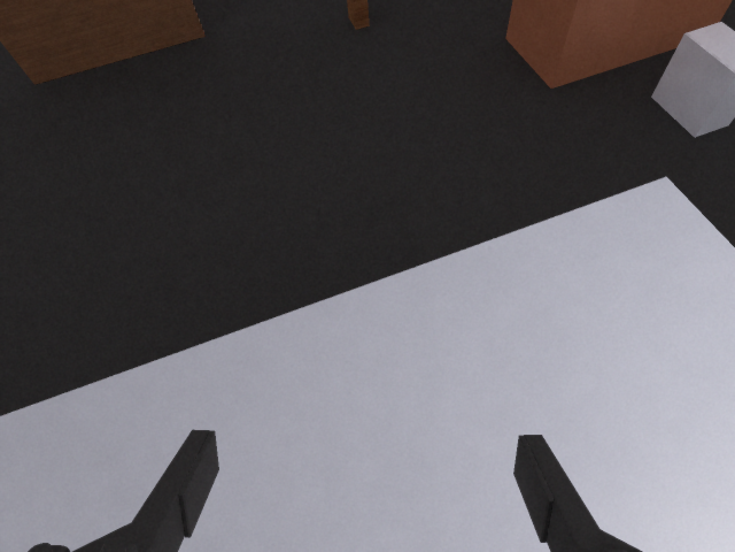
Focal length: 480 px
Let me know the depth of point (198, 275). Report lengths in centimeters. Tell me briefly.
Roughly 142.2 cm from the viewpoint.
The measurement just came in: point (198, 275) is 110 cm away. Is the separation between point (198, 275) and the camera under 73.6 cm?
no
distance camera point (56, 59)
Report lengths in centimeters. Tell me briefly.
Depth: 147.9 cm.
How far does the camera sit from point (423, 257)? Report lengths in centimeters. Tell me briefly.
It's 107.9 cm away.
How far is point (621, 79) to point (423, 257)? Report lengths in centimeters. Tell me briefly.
81 cm
